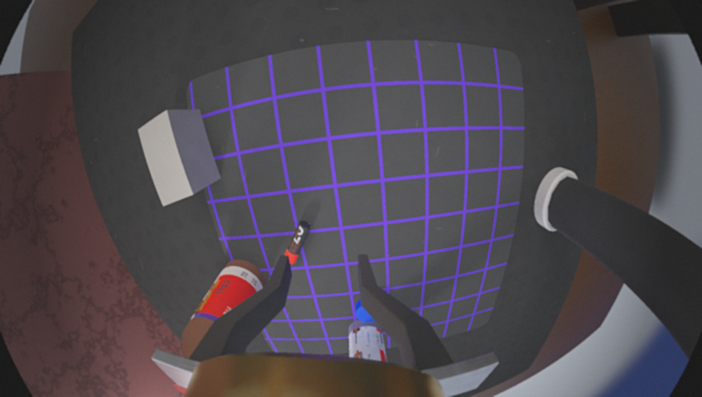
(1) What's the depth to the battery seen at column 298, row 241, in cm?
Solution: Measured from the camera, the battery seen at column 298, row 241 is 23.6 centimeters away.
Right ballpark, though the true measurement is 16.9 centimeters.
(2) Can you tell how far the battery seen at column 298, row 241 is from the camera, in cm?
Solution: Relative to the camera, the battery seen at column 298, row 241 sits at a depth of 16.9 centimeters.
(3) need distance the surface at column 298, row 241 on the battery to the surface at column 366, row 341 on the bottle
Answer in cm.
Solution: A straight line from the surface at column 298, row 241 on the battery to the surface at column 366, row 341 on the bottle would be 11.3 centimeters long.
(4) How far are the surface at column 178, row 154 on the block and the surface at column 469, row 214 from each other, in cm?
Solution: The surface at column 178, row 154 on the block and the surface at column 469, row 214 are 22 centimeters apart.
